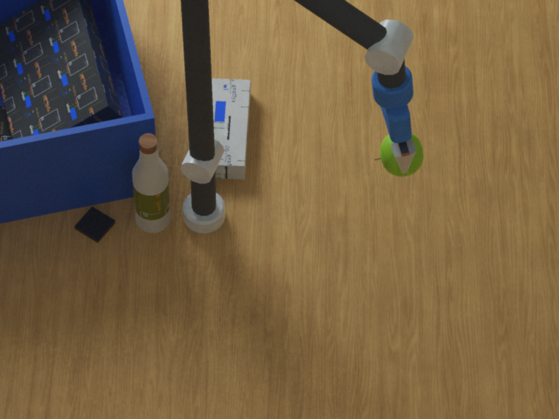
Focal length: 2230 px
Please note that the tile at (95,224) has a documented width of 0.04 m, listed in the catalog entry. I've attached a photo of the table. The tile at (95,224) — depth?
3.01 m.

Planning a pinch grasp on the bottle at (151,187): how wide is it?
0.05 m

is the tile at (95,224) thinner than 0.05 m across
yes

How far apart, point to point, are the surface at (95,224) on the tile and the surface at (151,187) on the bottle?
I get 0.13 m.

